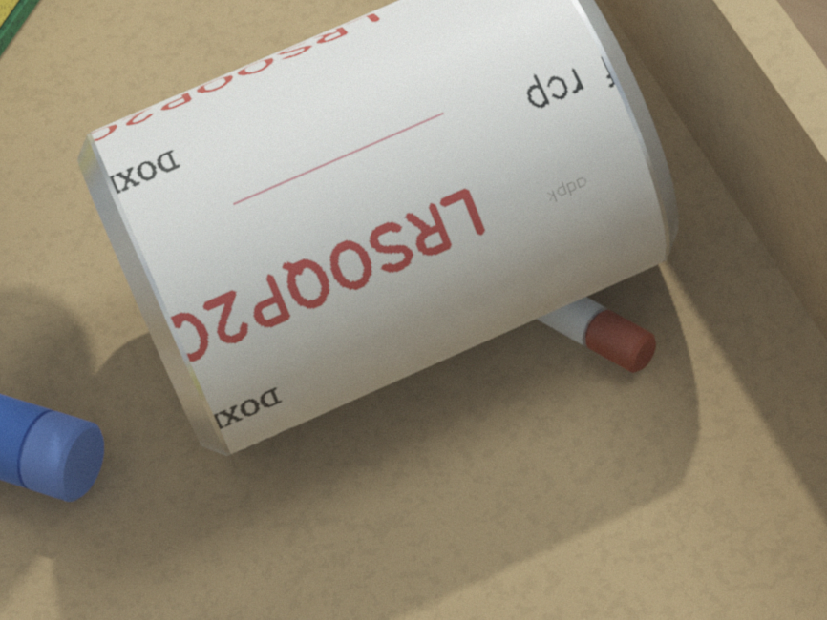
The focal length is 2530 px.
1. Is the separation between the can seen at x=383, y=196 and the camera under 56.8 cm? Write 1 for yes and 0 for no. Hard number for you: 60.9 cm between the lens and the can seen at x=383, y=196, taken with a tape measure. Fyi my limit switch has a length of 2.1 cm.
0
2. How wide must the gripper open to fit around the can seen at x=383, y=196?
about 8.7 cm
